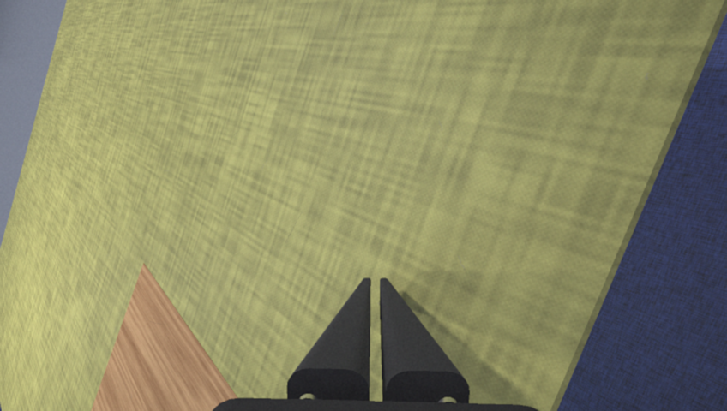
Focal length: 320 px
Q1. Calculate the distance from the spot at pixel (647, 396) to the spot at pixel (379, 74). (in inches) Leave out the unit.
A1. 28.6

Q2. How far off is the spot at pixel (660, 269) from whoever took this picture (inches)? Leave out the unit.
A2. 22.3

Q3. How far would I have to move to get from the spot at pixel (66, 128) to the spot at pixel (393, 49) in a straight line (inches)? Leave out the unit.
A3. 25.4

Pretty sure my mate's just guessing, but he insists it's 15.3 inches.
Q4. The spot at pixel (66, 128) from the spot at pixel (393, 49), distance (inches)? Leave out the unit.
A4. 25.4

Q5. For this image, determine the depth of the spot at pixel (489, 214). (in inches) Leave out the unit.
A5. 5.8

